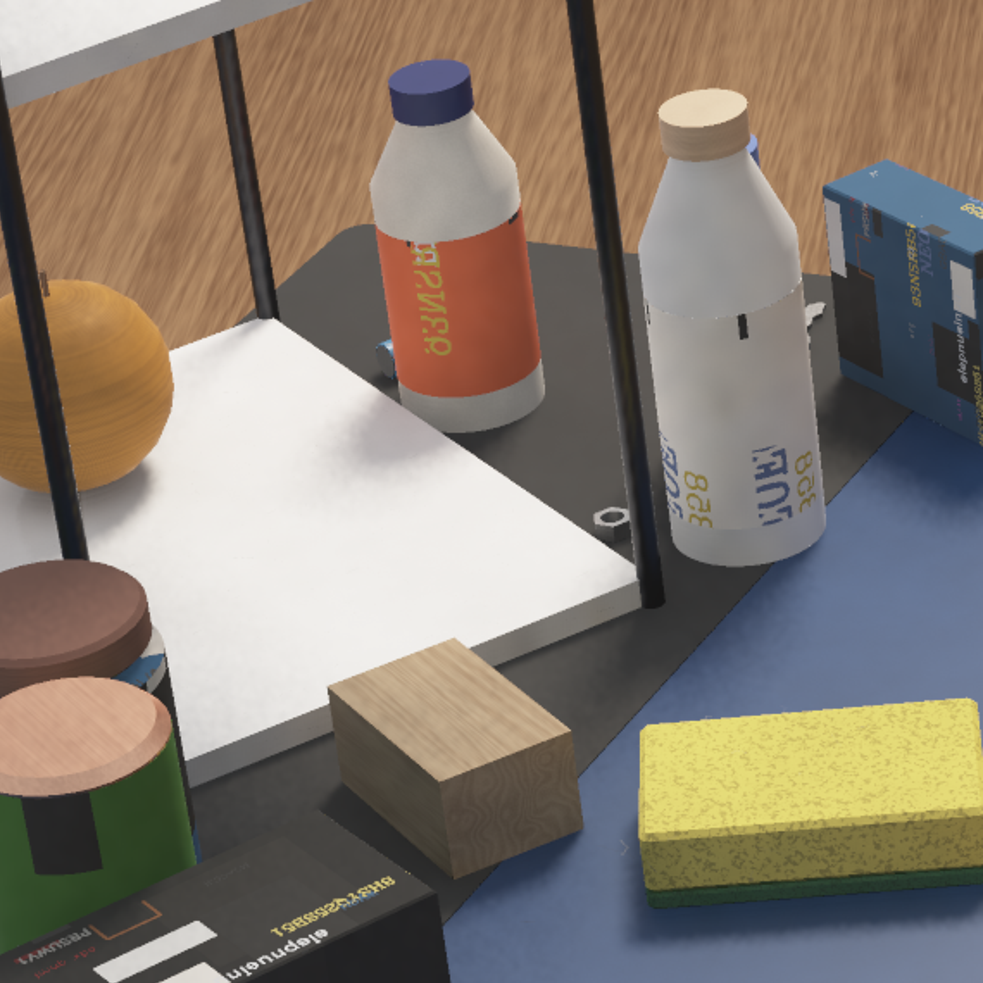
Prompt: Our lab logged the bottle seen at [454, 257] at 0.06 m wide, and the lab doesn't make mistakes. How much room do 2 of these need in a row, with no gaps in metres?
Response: Going by the figure you gave, it's 0.12 m.

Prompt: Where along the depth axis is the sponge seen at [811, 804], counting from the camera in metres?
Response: It's 1.83 m away.

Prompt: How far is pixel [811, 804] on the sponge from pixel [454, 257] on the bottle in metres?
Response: I get 0.39 m.

